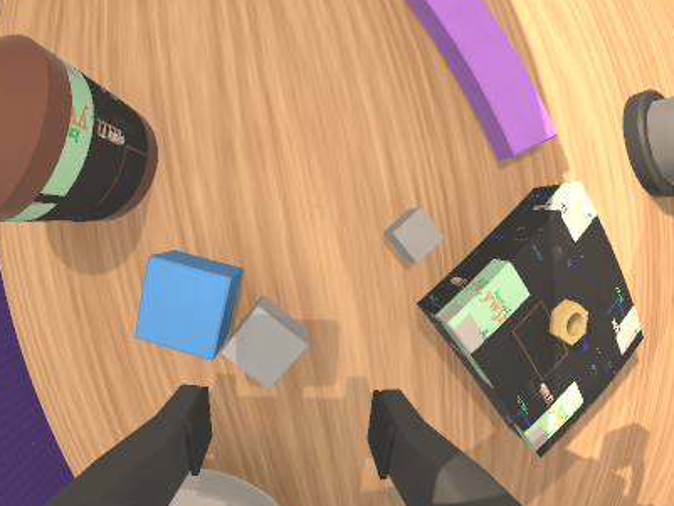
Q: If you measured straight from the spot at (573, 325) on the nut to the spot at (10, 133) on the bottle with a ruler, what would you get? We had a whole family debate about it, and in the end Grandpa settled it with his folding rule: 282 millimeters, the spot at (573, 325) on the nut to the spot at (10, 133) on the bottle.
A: 282 millimeters
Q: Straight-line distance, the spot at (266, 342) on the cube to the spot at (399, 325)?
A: 89 millimeters
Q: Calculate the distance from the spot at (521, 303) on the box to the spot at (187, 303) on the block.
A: 178 millimeters
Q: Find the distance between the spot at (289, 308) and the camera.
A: 216 millimeters
